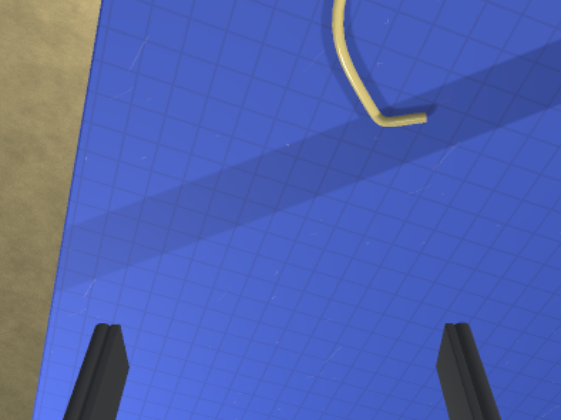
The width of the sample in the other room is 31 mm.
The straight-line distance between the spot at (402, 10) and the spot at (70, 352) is 416 mm.
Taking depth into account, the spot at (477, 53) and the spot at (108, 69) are 238 mm apart.
